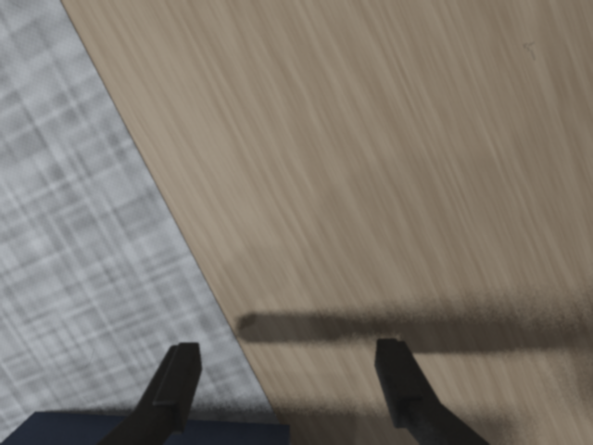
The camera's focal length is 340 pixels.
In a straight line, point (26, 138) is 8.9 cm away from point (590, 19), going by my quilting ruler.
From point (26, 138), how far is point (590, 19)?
8.9 cm
